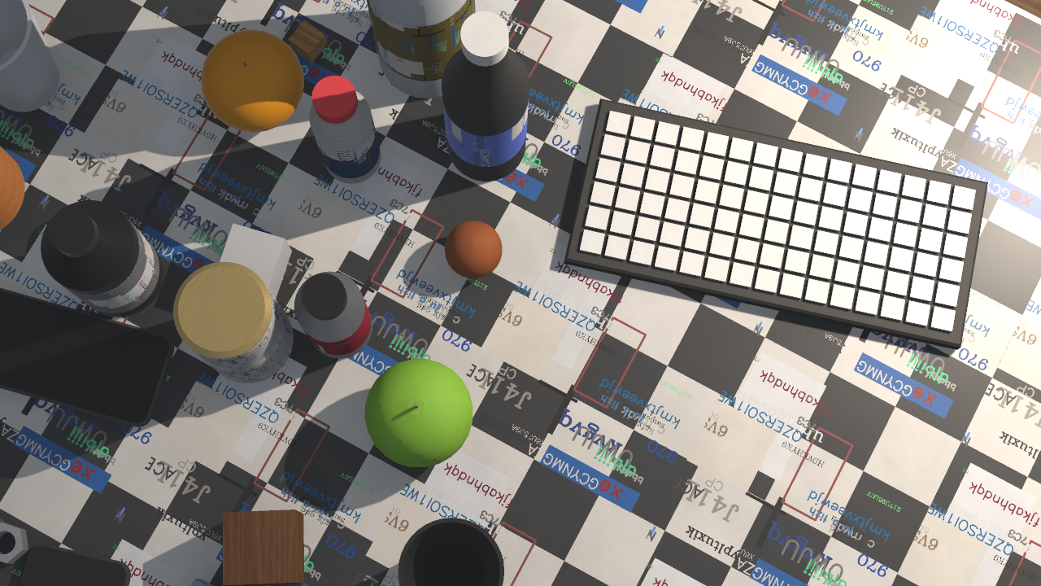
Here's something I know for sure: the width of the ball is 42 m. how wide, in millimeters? About 42 mm, going by the photo. Is 42 m a typo?
